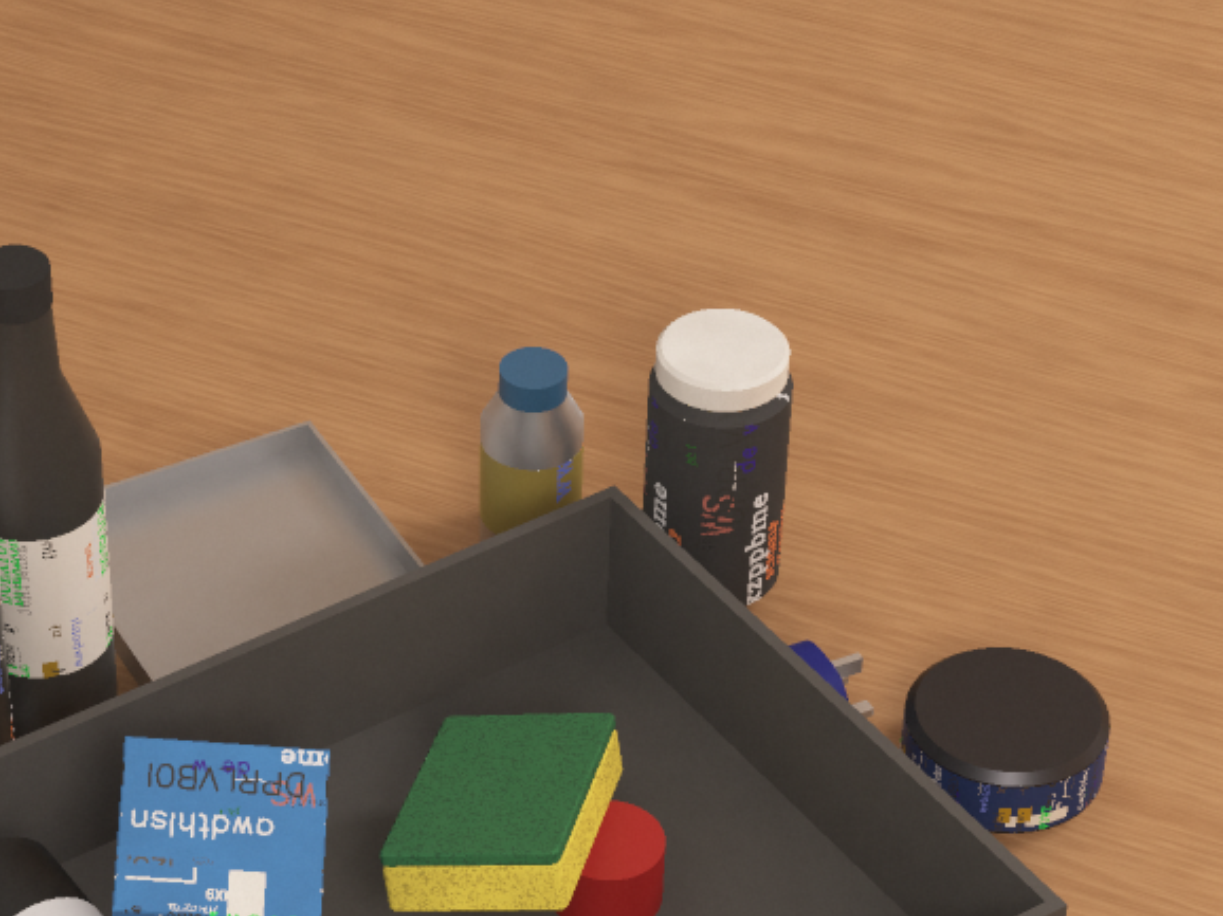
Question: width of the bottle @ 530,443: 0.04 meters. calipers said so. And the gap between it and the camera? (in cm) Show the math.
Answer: Actual size ≈ 4.0 cm, as given
Edges: (481, 444), (582, 444)
Size in the image = 582 - 481 = 101 px
Focal length ≈ 4070 px
Depth = focal length * actual size / size in the image = 4070 * 4.0 / 101 = 161.2 cm
